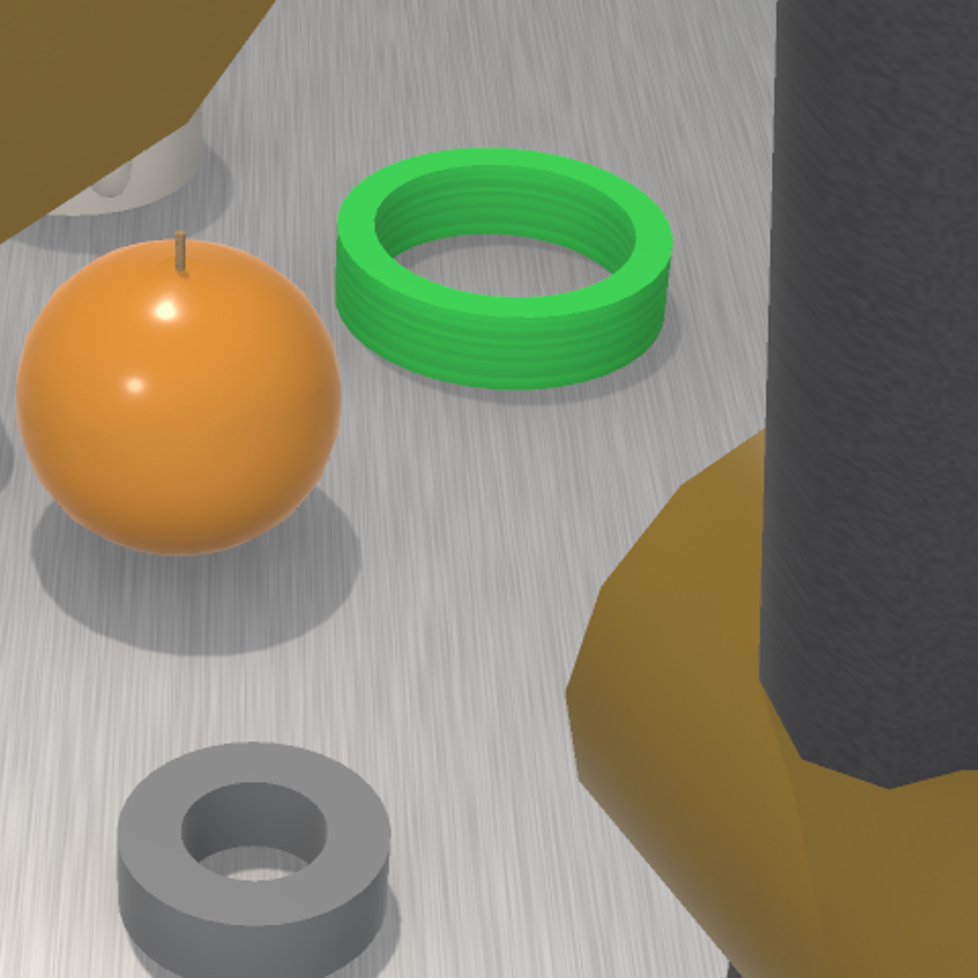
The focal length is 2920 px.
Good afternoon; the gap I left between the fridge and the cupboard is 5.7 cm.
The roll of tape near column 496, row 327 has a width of 9.4 cm.
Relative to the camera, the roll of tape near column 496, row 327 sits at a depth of 80.8 cm.
